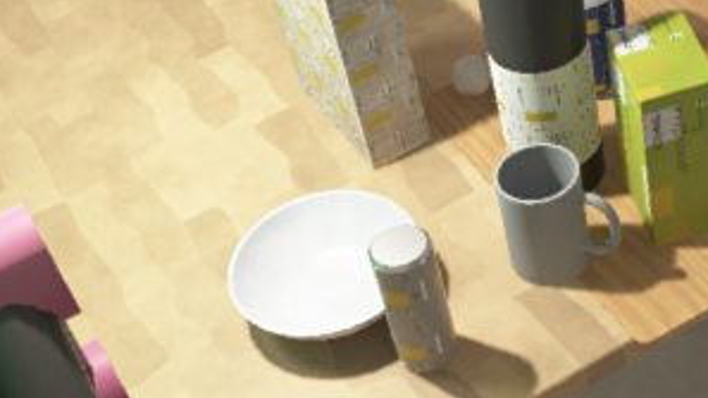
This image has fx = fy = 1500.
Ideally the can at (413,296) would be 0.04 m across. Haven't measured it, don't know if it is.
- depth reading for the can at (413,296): 1.2 m
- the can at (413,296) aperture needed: 0.05 m
